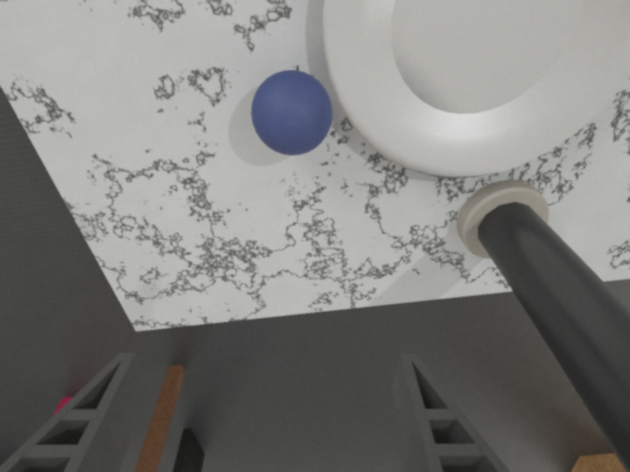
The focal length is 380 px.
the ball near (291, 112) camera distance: 28.2 centimeters
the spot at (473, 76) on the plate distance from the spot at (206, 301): 37.6 centimeters
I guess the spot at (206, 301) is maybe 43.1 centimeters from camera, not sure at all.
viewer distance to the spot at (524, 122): 34.9 centimeters
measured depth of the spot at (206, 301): 47.3 centimeters
